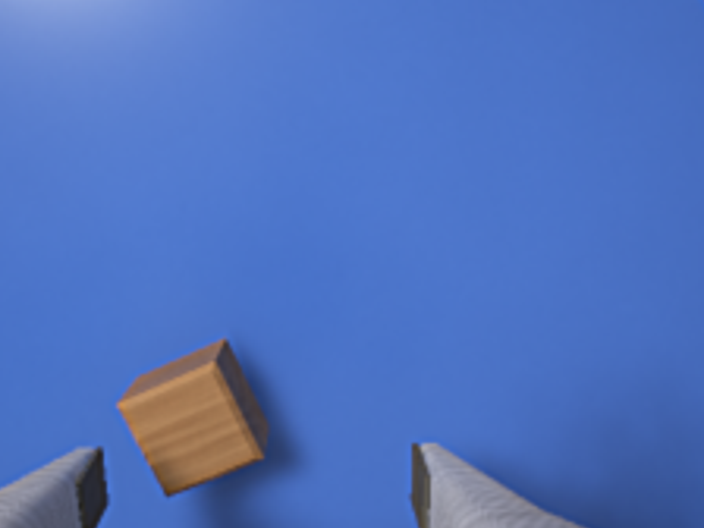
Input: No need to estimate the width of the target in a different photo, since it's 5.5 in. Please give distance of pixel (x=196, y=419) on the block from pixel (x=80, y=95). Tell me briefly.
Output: I get 3.2 in.
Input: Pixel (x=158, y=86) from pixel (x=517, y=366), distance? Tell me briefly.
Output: Somewhere around 4.4 in.
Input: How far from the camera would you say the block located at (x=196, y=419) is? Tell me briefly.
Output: 6.6 in from the camera.
